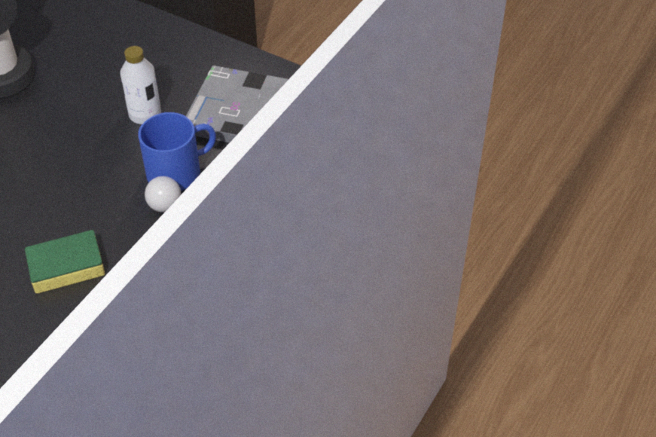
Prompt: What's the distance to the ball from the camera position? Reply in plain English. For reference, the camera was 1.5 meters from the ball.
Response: The ball sits 1.5 meters from the camera.

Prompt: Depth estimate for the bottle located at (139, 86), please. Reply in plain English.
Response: The camera sees the bottle located at (139, 86) at a depth of 1.6 meters.

